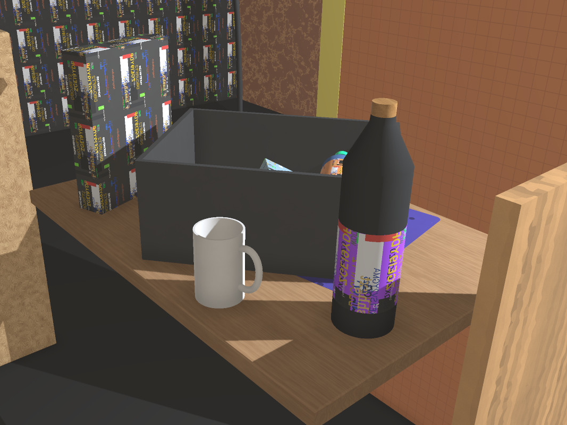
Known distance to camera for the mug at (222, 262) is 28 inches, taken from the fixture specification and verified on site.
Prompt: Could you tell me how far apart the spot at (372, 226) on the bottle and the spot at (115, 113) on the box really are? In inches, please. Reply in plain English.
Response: It comes to 19.1 inches.

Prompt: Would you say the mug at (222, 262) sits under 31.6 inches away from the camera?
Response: Yes.

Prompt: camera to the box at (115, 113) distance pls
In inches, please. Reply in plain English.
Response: The camera is 36.8 inches from the box at (115, 113).

